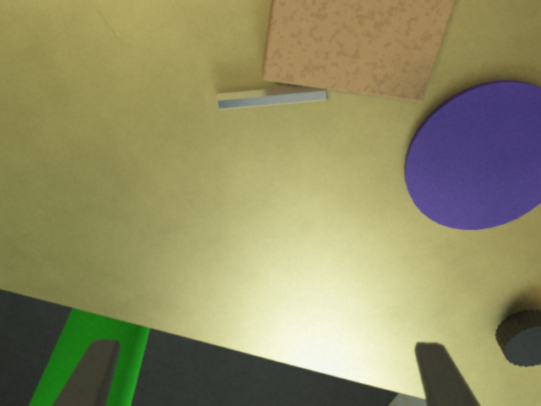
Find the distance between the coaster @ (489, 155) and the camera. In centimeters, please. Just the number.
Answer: 27.3
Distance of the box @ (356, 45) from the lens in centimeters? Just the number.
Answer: 22.1
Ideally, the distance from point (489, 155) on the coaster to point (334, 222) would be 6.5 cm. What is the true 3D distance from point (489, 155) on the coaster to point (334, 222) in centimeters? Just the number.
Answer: 9.3
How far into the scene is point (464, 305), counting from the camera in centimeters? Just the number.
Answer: 33.7
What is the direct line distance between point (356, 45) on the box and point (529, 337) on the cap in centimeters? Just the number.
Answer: 23.7
